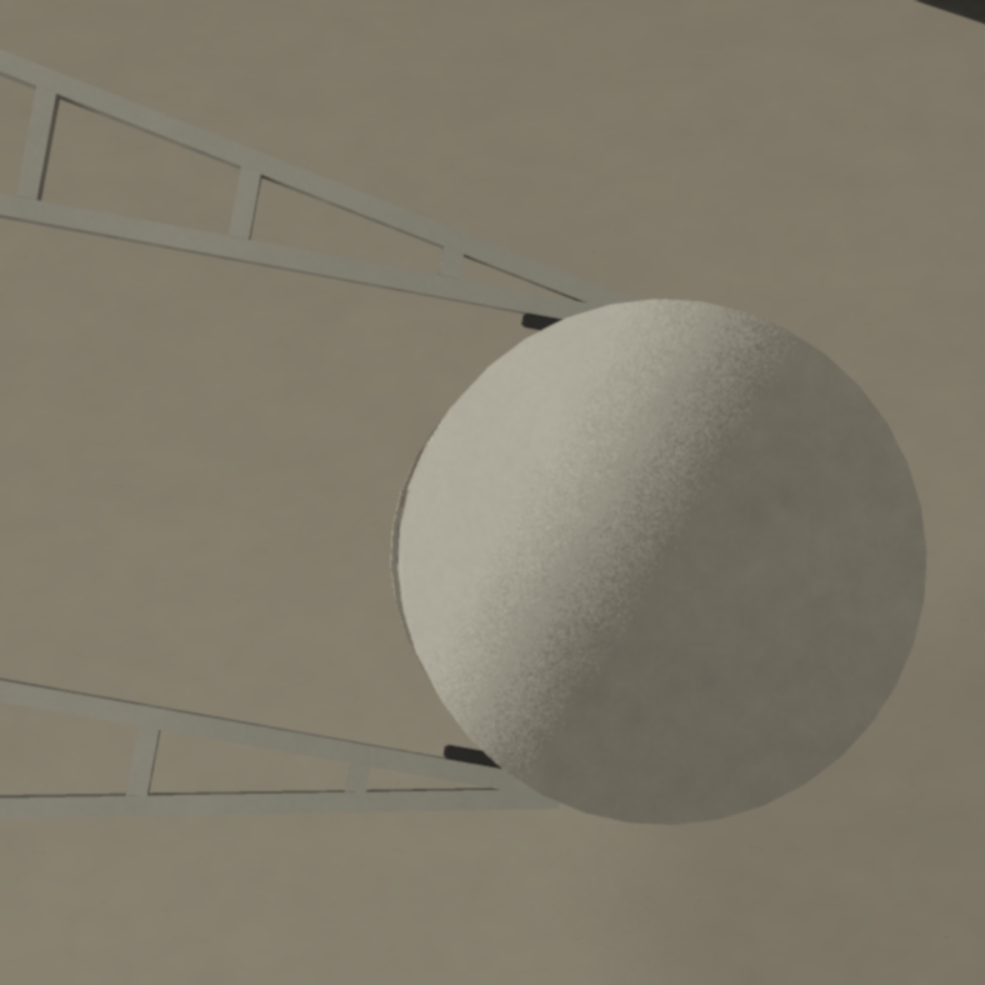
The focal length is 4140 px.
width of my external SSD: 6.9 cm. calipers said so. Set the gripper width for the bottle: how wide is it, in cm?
6 cm
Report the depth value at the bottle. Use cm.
47.2 cm
